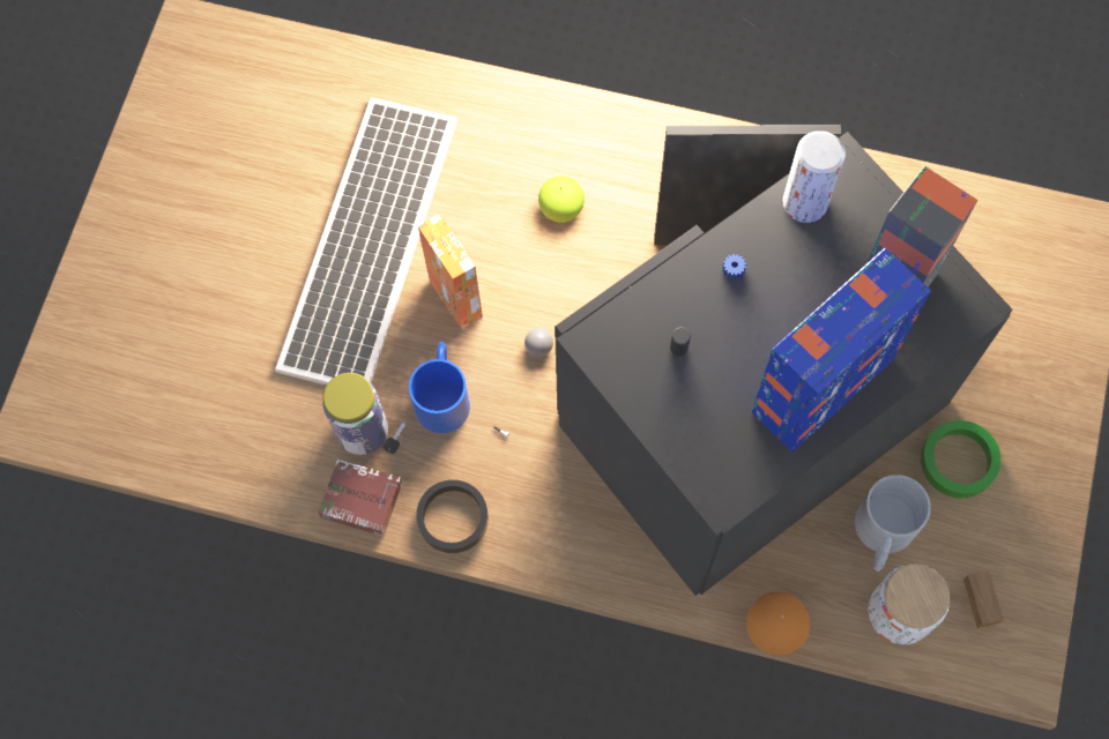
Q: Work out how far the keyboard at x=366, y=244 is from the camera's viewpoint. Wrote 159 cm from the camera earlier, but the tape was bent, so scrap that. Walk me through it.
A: True size ≈ 12.9 cm
Edge pixels: (323, 231), (410, 259)
Size in the image = √((410 − 323)² + (259 − 231)²) = 91 px
Focal length ≈ 1580 px
Distance = focal length × true size ÷ size in the image = 1580 × 12.9 ÷ 91 = 224.0 cm
